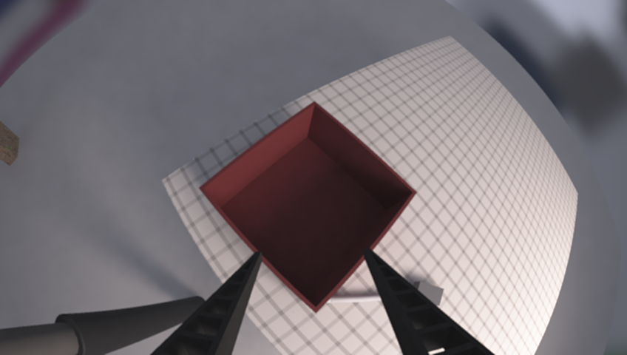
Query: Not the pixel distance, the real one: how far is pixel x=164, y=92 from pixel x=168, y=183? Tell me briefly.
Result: Close to 1376mm.
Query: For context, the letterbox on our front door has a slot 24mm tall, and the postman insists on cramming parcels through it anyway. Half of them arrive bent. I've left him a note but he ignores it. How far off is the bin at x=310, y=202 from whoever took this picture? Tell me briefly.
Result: 358mm.
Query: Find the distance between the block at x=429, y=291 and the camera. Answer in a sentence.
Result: It's 310mm away.
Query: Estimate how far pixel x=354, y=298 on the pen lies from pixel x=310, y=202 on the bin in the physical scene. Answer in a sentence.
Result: I'd say 157mm.
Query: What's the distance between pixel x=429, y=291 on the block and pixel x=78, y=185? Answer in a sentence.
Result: I'd say 1780mm.
